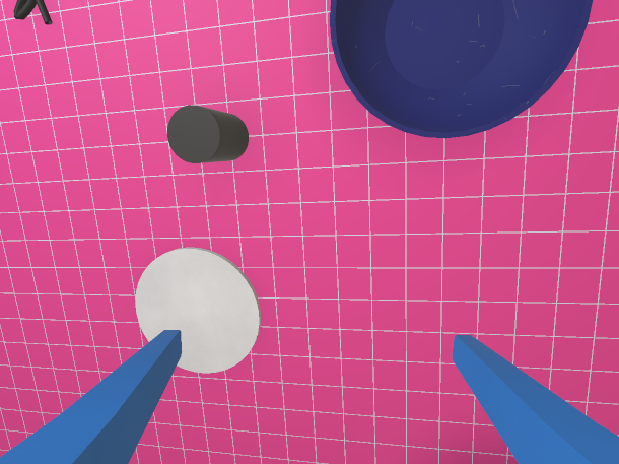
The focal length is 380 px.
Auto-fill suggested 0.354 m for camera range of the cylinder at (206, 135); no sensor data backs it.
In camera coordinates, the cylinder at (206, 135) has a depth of 0.216 m.
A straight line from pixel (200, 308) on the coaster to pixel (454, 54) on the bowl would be 0.244 m long.
